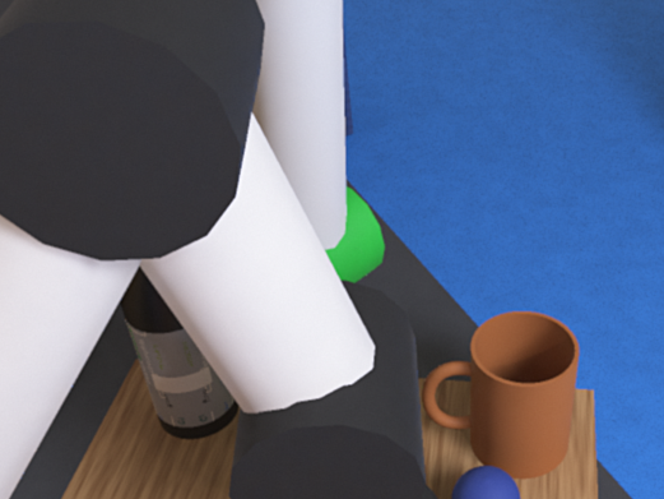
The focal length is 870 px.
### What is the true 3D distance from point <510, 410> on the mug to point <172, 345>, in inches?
9.7 in.

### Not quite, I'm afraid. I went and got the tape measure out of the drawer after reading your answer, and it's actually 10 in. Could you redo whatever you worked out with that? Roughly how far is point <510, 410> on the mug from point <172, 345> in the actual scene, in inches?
10 in.

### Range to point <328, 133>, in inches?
22.7 in.

